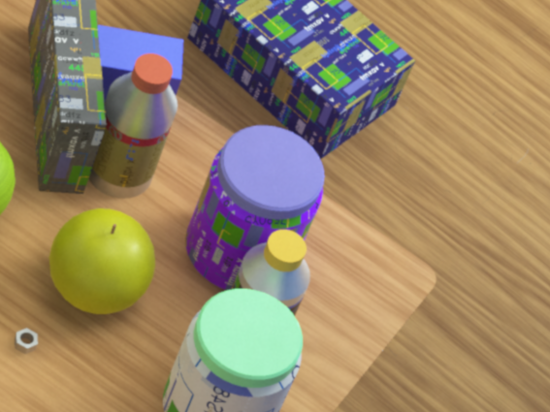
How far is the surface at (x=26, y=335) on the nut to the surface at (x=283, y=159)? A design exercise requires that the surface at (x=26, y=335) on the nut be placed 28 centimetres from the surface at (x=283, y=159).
24 centimetres

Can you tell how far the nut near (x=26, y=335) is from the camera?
224 centimetres

